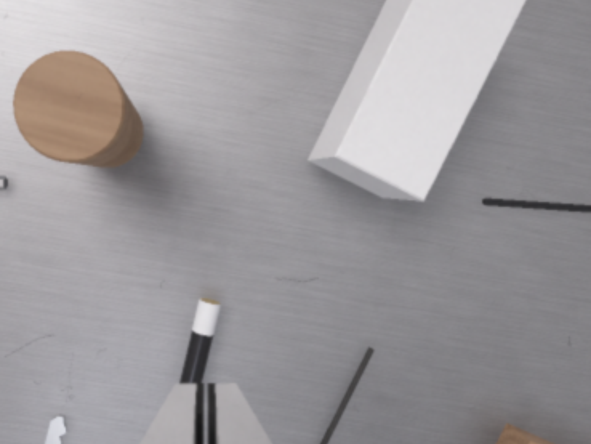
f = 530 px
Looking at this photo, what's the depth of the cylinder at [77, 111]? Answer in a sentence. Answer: It's 15 centimeters away.
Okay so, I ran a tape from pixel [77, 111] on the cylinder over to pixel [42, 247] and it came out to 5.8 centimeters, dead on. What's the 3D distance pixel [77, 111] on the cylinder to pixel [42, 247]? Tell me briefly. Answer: 5.8 centimeters
